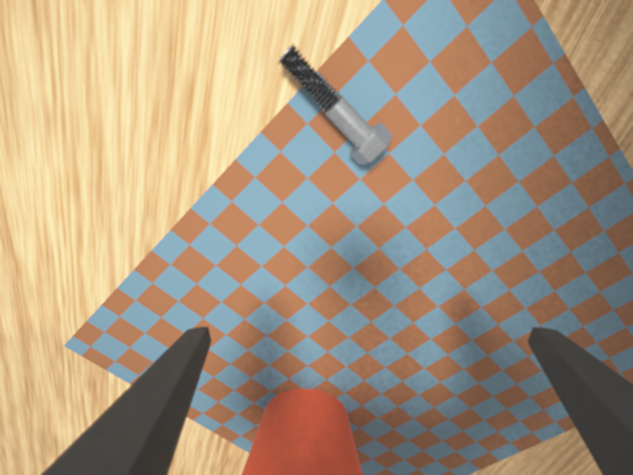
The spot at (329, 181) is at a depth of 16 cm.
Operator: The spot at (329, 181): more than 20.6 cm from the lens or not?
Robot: No
